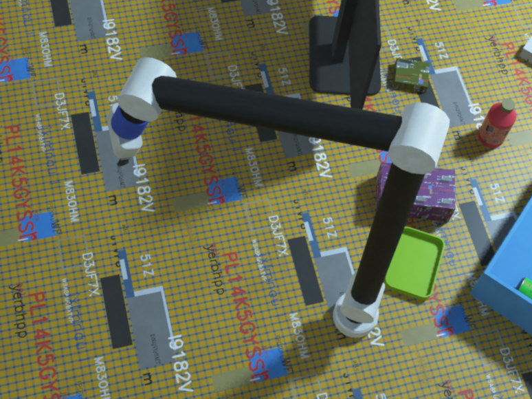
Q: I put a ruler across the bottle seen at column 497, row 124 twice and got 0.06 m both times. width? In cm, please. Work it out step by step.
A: Physical size ~ 6.0 cm (given)
Answer: 6.0 cm
